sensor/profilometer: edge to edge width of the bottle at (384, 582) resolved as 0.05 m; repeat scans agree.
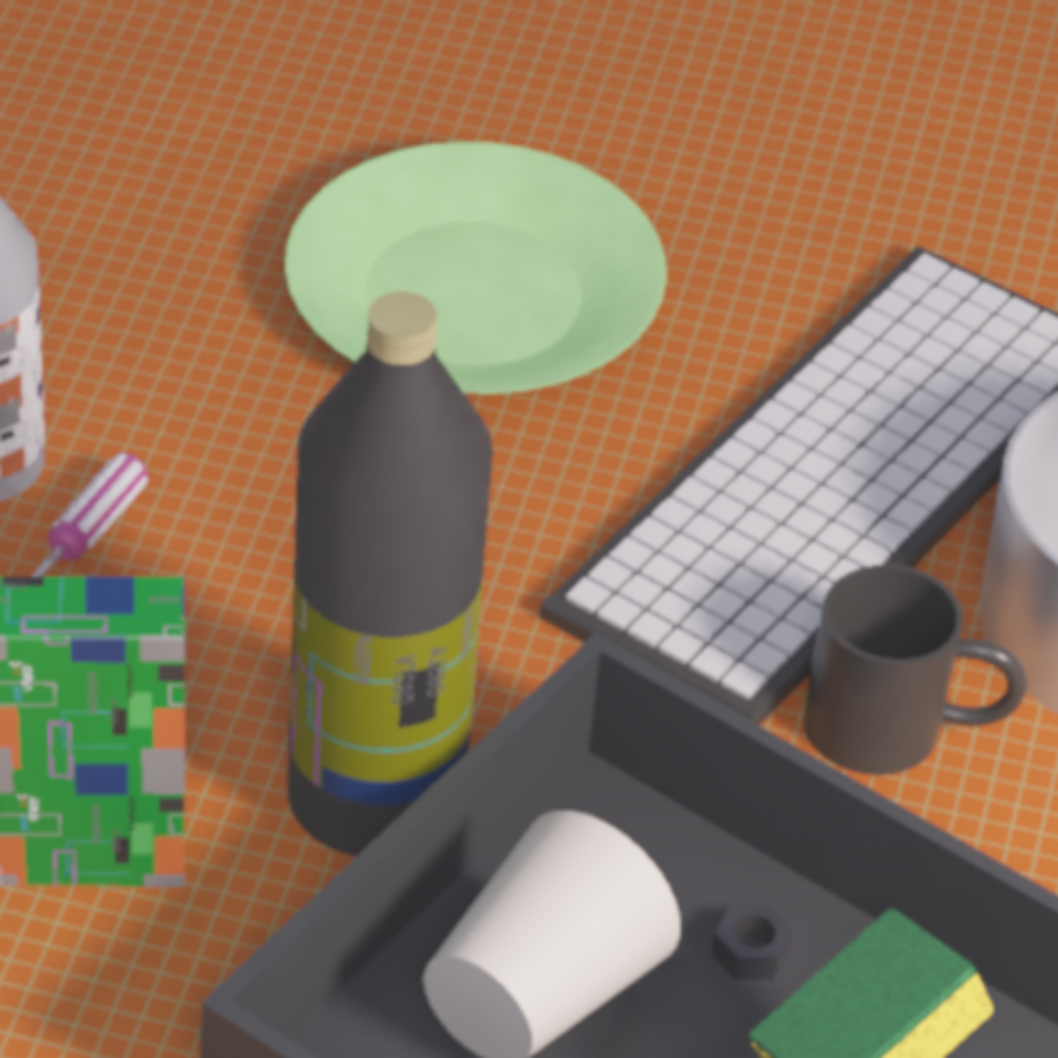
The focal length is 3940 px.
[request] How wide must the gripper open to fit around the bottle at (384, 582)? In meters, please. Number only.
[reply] 0.05
